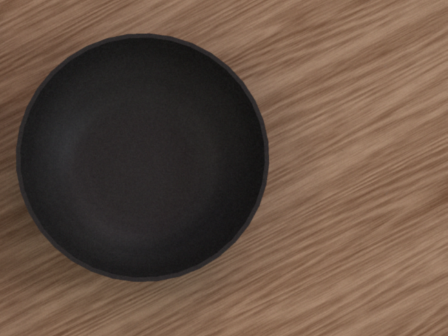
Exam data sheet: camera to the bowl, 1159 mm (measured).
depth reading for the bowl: 1159 mm
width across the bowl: 169 mm
